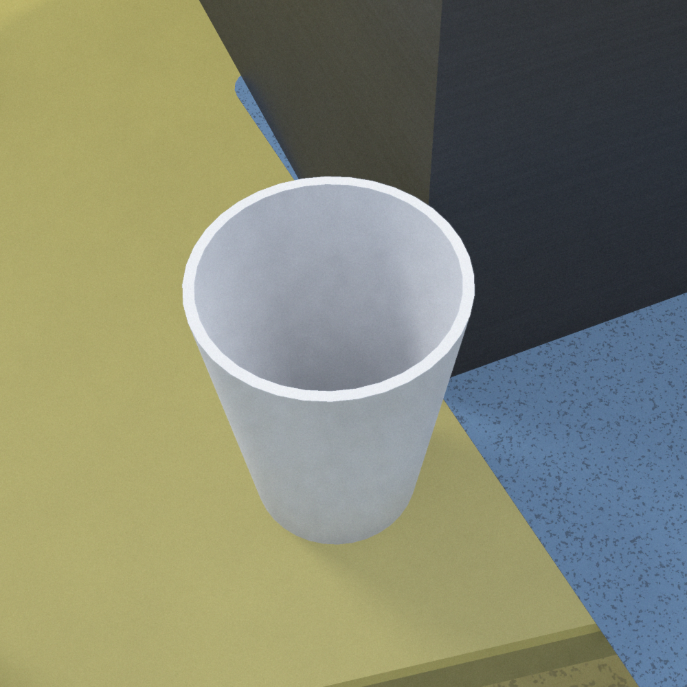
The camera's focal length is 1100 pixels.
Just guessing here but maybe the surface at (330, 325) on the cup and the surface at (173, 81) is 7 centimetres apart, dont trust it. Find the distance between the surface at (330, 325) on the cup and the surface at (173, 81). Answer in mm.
191
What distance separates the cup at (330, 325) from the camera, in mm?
350
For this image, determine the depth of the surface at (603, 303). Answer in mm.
393
